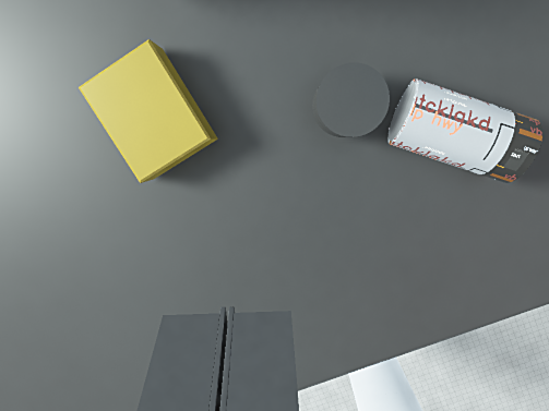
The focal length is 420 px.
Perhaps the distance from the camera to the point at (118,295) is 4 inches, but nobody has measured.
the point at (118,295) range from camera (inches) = 10
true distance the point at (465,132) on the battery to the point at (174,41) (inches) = 6
